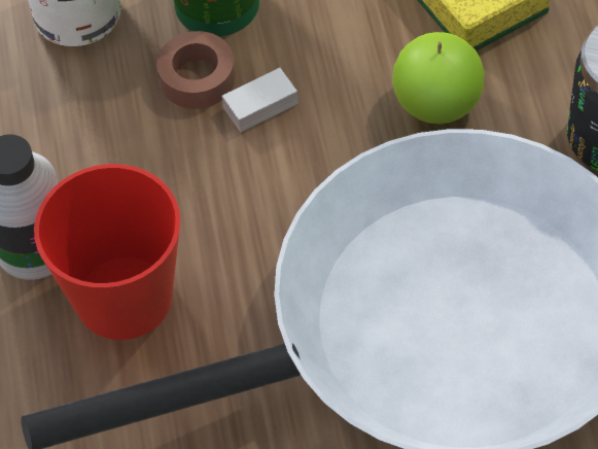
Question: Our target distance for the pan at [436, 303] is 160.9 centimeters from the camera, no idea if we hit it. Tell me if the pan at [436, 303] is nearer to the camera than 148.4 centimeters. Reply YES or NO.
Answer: YES

